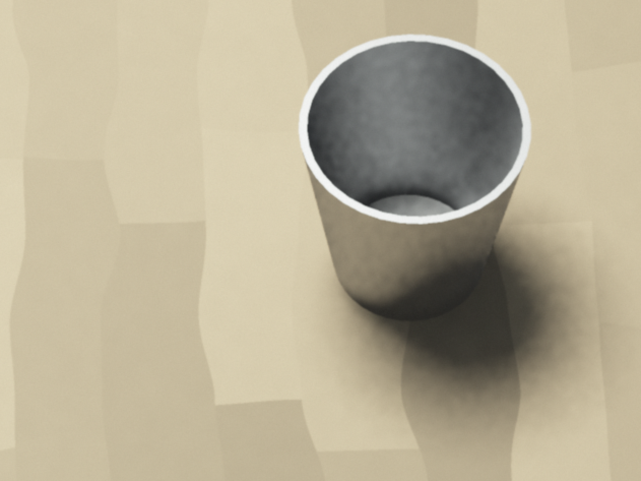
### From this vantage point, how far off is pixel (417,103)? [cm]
~106.1 cm

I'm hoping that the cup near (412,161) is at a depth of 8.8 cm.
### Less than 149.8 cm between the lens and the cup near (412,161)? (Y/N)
Y

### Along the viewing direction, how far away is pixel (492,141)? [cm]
~105 cm

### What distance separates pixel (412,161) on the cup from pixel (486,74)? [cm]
~6.8 cm

